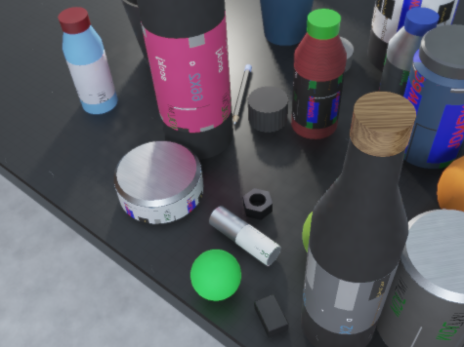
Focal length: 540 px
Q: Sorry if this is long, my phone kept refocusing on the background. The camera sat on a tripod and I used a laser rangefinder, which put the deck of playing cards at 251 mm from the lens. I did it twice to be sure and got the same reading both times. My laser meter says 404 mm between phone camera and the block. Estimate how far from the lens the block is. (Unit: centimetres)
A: 40.4
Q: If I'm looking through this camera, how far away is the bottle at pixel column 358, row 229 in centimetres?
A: 28.4
